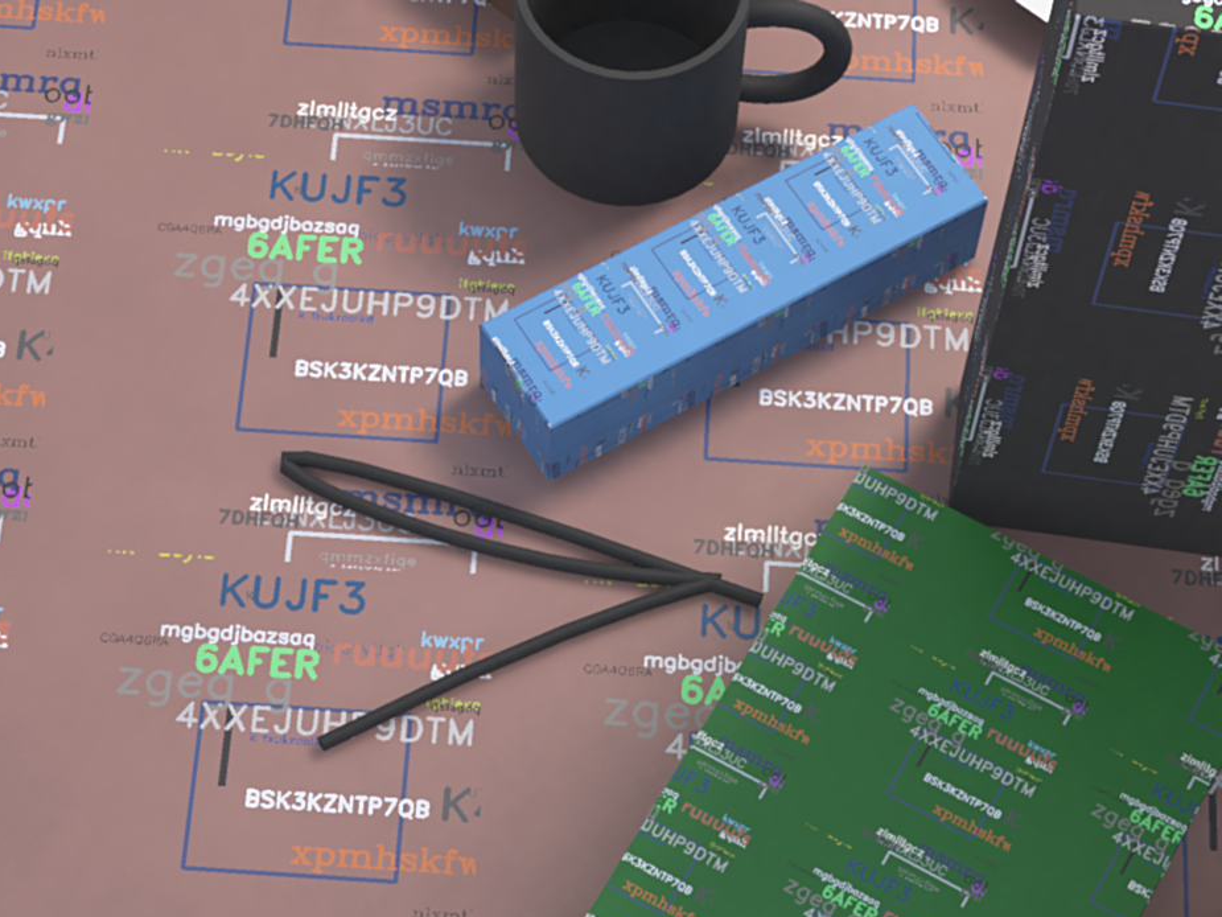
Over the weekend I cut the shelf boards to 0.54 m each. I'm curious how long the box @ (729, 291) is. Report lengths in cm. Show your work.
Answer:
Depth ≈ 113.3 cm
Edges: (500, 410), (962, 167)
Size in the image = √((962 − 500)² + (410 − 167)²) = 522 px
Focal length ≈ 3370 px
Actual size = depth × size in the image ÷ focal length = 113.3 × 522 ÷ 3370 = 17.5 cm
